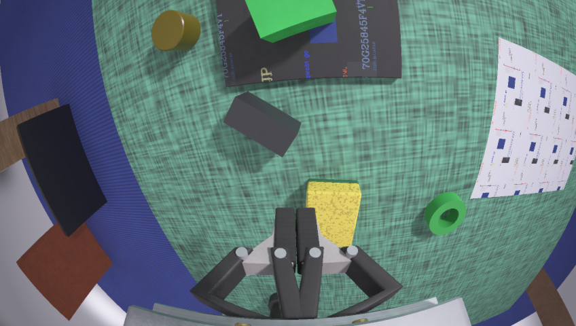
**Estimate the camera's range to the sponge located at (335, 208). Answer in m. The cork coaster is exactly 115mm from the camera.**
0.227 meters

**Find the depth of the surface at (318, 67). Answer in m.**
0.188 meters

